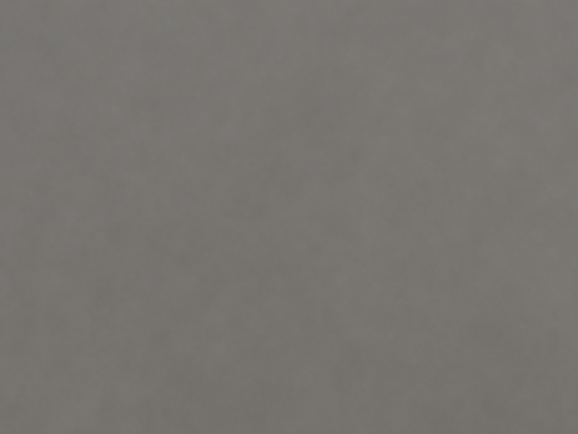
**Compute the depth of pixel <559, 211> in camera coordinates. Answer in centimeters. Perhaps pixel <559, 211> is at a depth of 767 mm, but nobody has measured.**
51.3 centimetres

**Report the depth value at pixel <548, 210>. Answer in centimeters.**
51.2 centimetres

